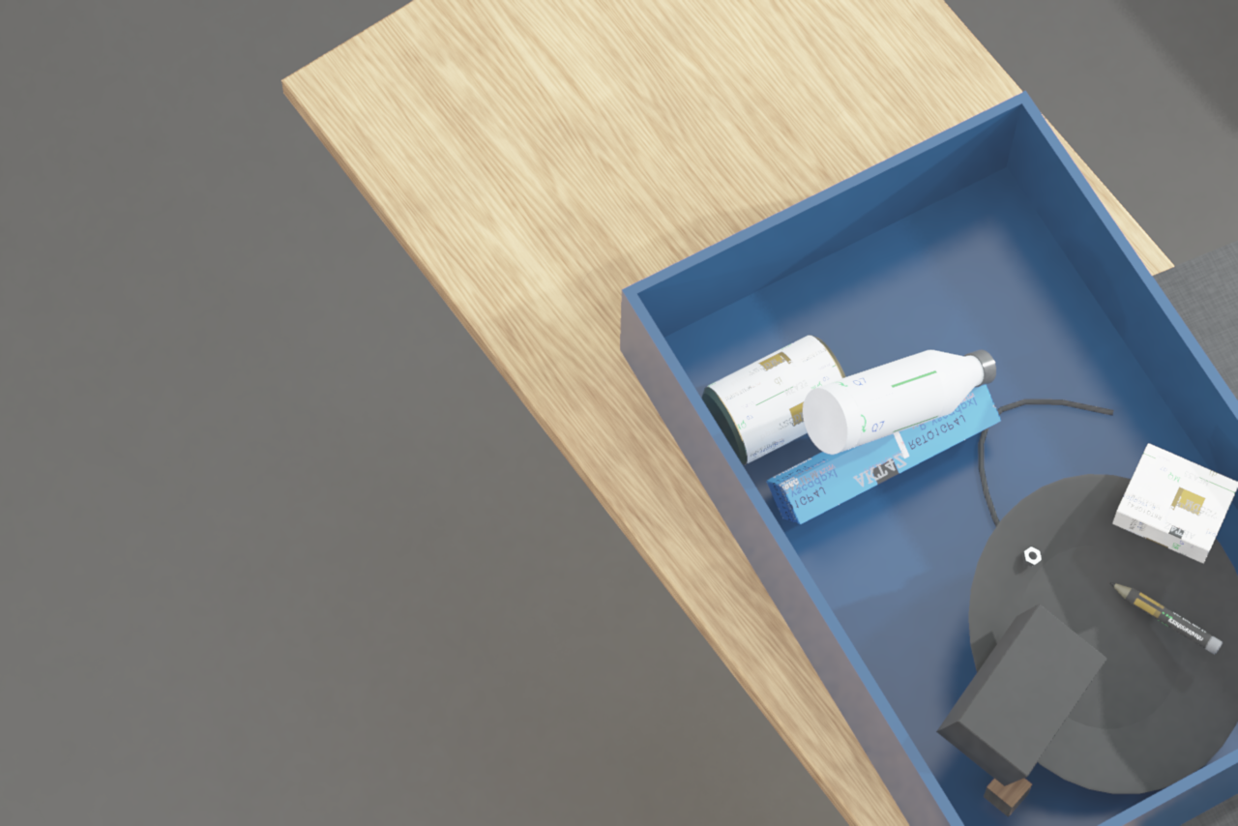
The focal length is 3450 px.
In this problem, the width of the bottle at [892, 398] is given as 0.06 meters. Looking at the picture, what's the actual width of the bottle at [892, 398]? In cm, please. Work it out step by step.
Actual span ~ 6.0 cm (given)
No estimate is needed, so the answer is 6.0 cm.
